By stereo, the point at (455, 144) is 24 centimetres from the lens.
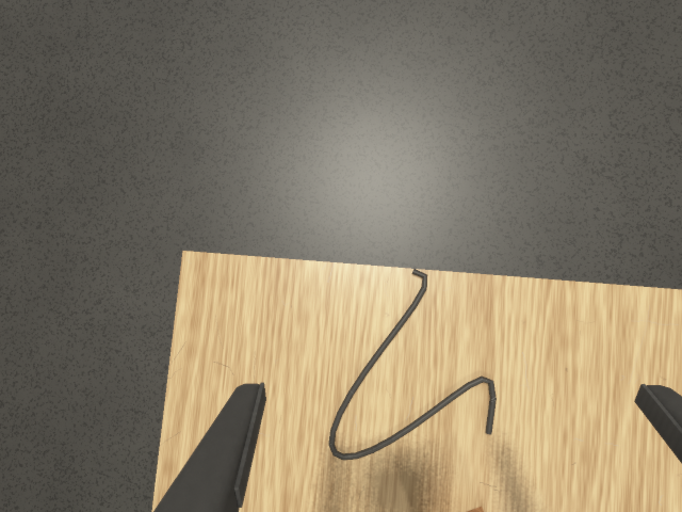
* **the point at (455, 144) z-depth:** 24 centimetres.
